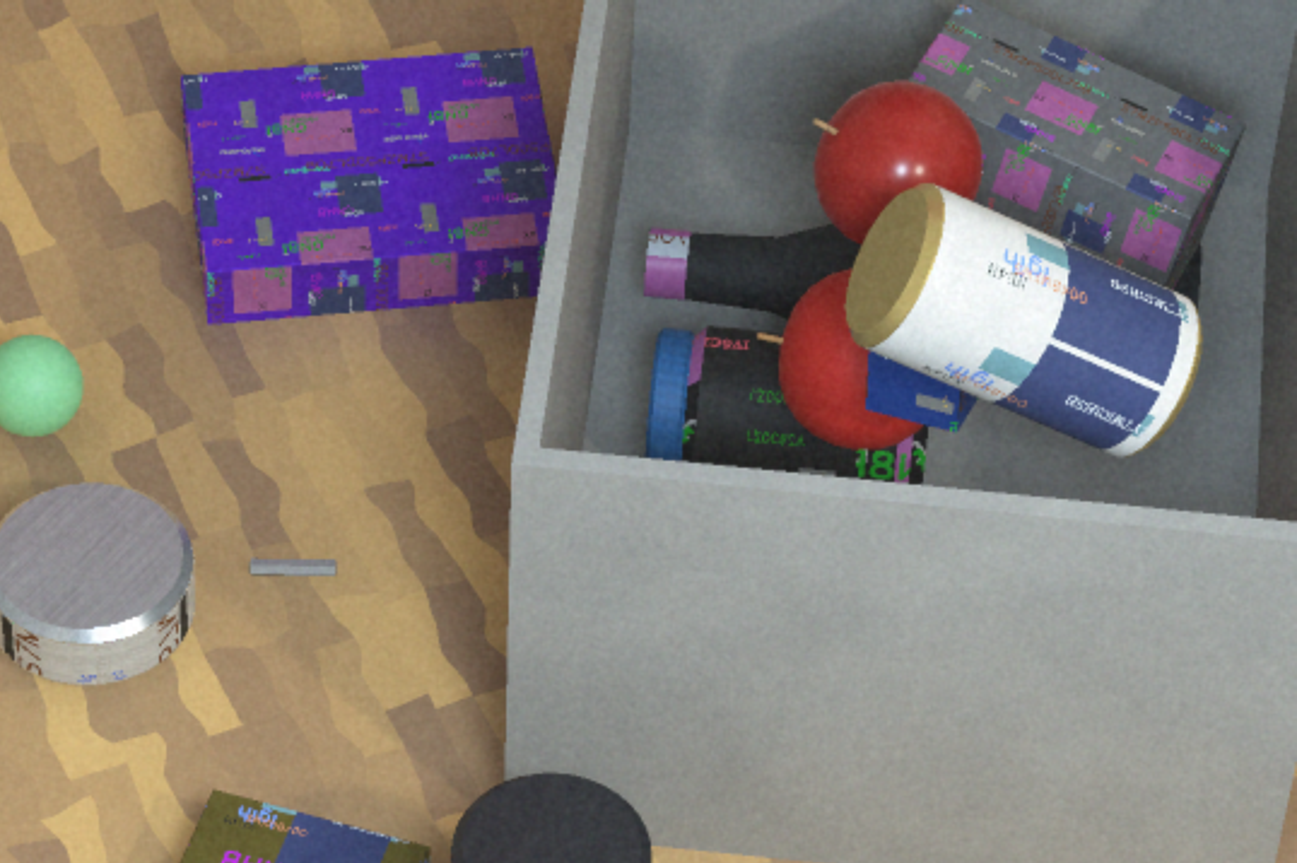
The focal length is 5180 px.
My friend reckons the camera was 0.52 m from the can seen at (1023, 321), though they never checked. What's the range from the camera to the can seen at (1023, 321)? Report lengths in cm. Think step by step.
Real size ≈ 6.5 cm
Edges: (989, 400), (1059, 242)
Size in the image = √((1059 − 989)² + (400 − 242)²) = 173 px
Distance = focal length × real size ÷ size in the image = 5180 × 6.5 ÷ 173 = 194.6 cm
